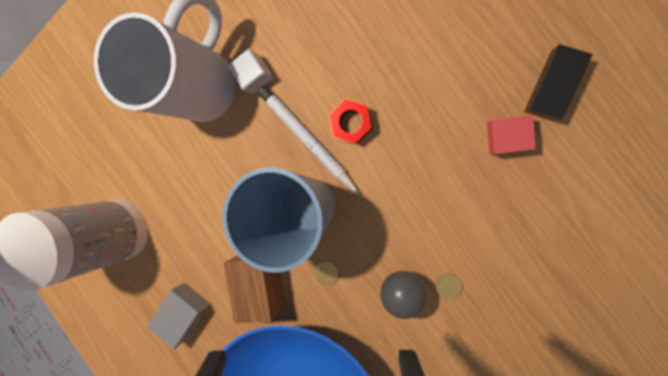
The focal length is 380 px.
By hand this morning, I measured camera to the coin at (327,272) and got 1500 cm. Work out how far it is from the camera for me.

It looks closer to 34.8 cm, so I'd double-check that 1500 cm.

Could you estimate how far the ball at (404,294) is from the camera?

29.8 cm.

